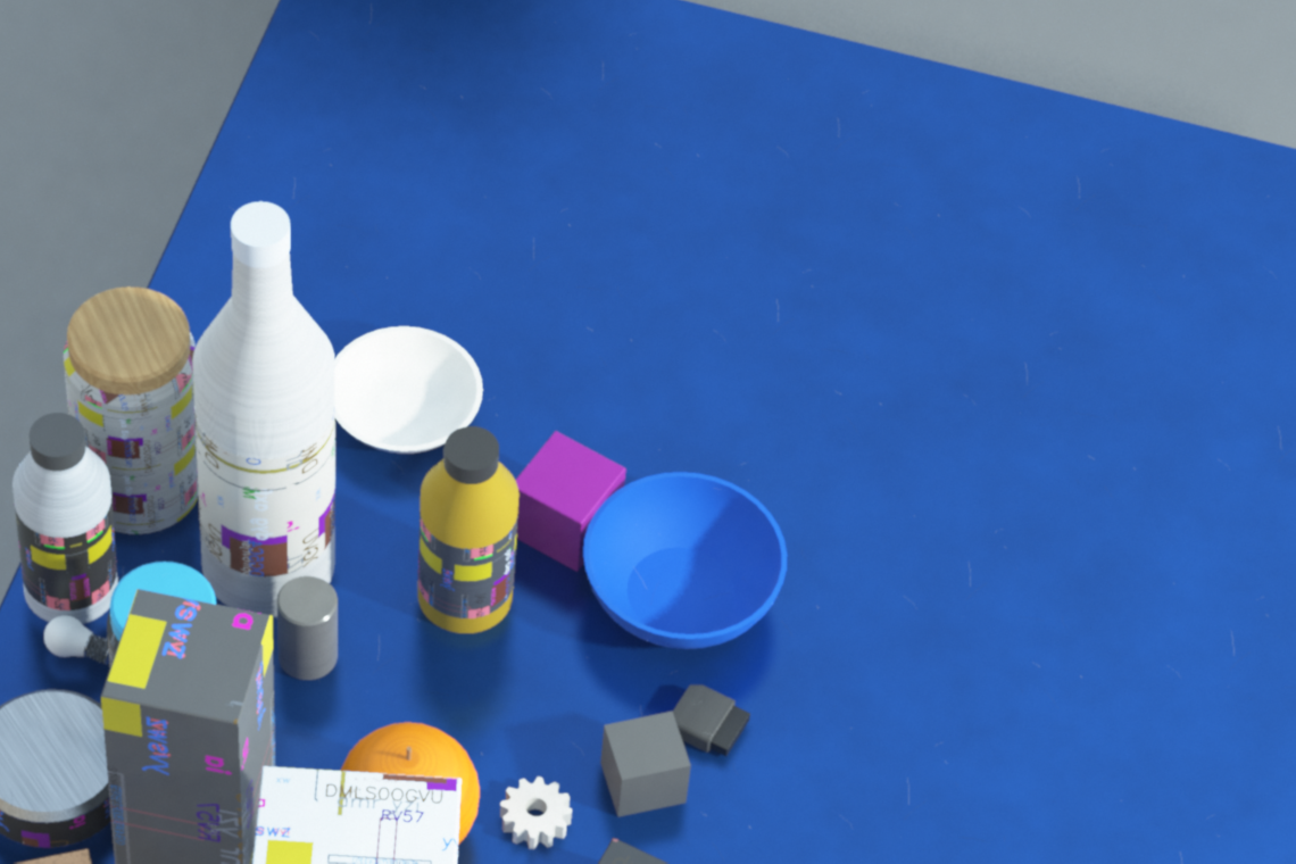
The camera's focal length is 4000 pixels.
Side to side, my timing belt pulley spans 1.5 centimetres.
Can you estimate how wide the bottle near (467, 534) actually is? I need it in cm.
About 5 centimetres
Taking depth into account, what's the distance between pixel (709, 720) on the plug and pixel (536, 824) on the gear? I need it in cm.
About 12 centimetres
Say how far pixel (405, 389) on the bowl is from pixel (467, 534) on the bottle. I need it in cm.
About 20 centimetres
